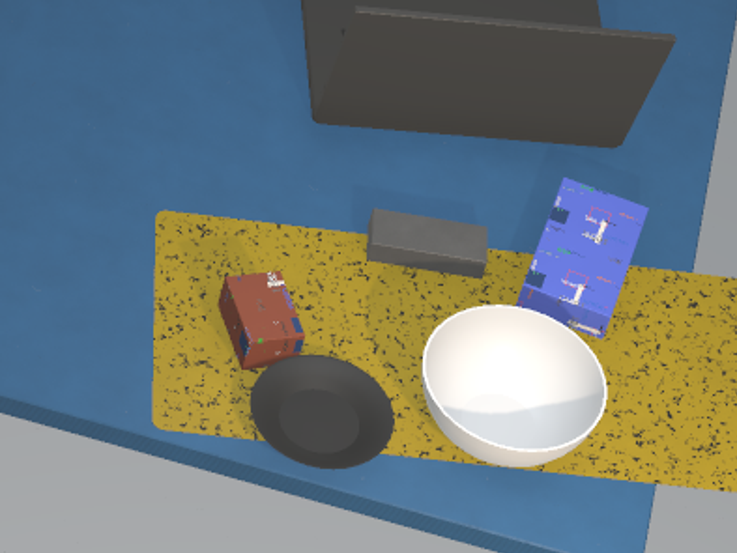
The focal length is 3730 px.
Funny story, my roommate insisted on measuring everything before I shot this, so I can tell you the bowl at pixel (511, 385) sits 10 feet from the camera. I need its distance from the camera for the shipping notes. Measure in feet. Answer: You said it's 10 feet.
